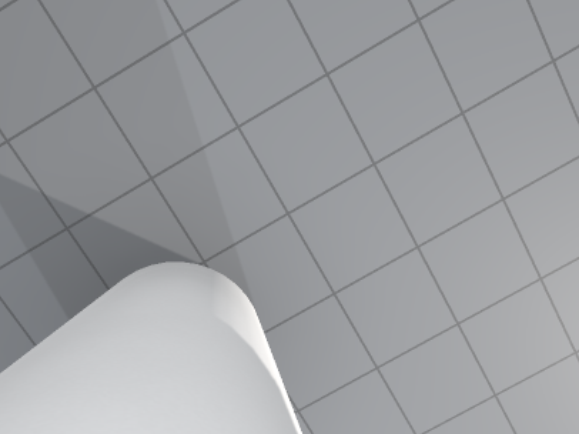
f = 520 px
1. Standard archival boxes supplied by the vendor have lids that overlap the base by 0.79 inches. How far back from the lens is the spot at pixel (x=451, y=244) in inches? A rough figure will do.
Approximately 6 inches.
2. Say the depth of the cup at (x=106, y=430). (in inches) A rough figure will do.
The camera is 2 inches from the cup at (x=106, y=430).
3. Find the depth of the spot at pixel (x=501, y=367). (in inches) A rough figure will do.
Somewhere near 7 inches.
